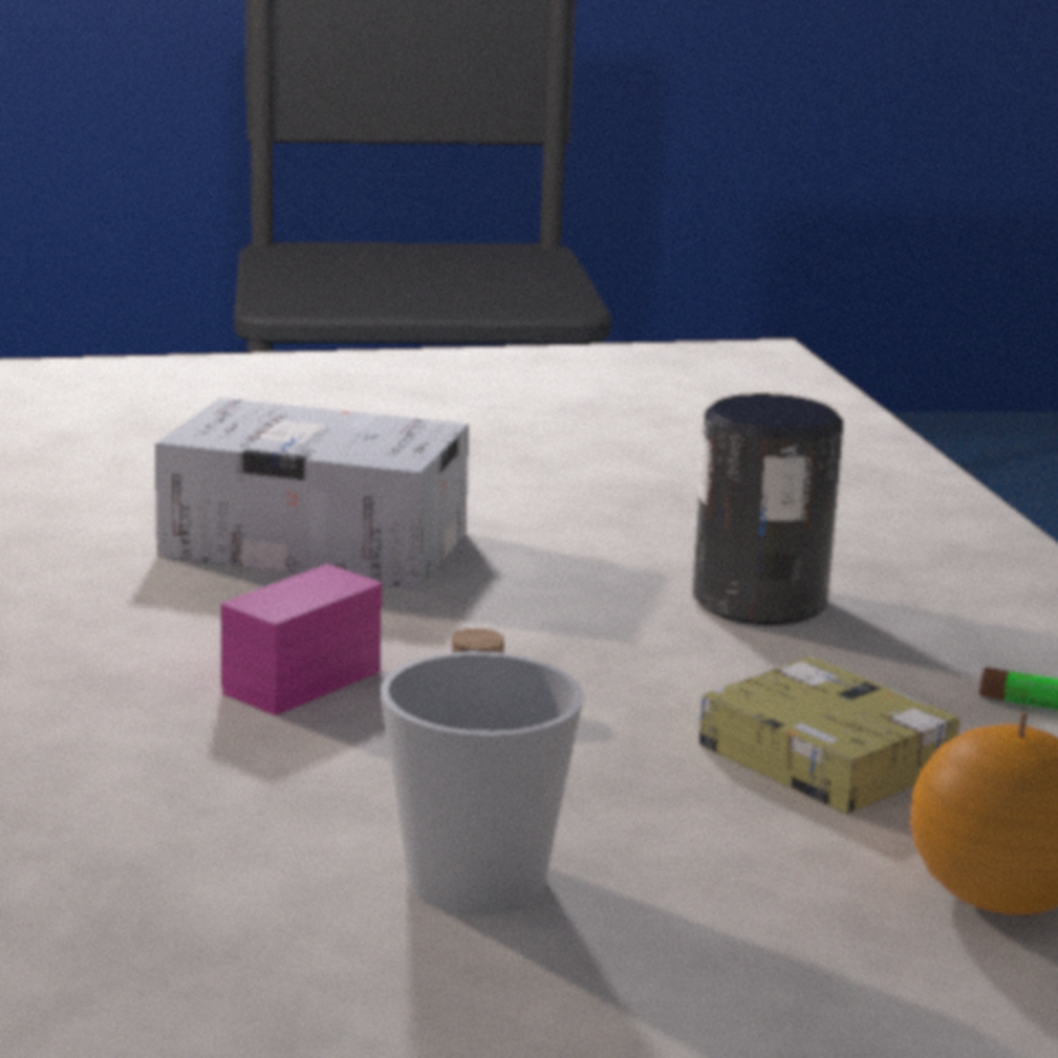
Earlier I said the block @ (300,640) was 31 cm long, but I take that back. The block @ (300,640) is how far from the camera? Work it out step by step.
Physical span ≈ 8.3 cm
Edges: (222, 669), (379, 611)
Span in the image = √((379 − 222)² + (669 − 611)²) = 167 px
Focal length ≈ 2180 px
Distance = focal length × physical span ÷ span in the image = 2180 × 8.3 ÷ 167 = 108.3 cm
